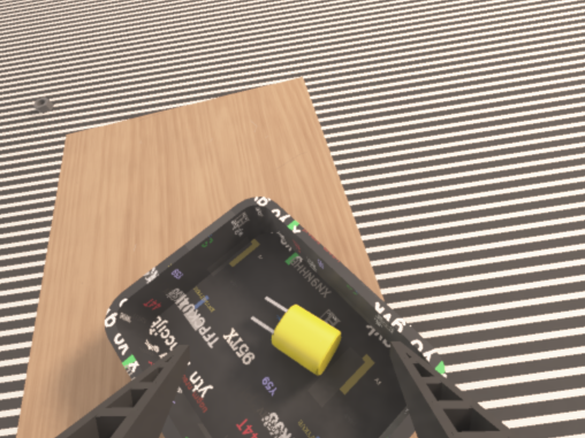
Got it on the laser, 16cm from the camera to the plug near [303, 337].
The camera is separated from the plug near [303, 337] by 16cm.
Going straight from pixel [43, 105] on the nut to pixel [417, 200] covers 33cm.
